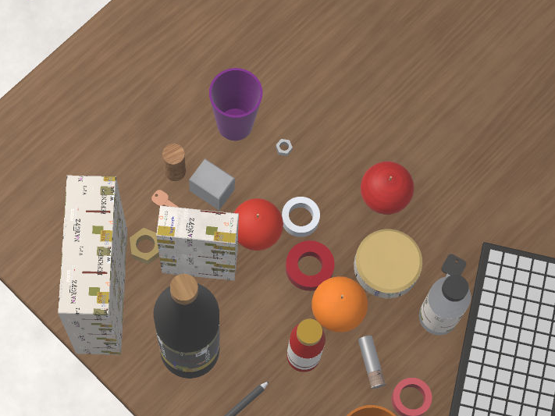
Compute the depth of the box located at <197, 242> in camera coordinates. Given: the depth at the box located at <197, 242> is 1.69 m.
The distance from the camera to the box located at <197, 242> is 1.69 m.
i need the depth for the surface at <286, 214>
Seen from the camera, the surface at <286, 214> lies at a depth of 1.85 m.
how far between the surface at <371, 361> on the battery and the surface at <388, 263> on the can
The distance from the surface at <371, 361> on the battery to the surface at <388, 263> on the can is 0.13 m.
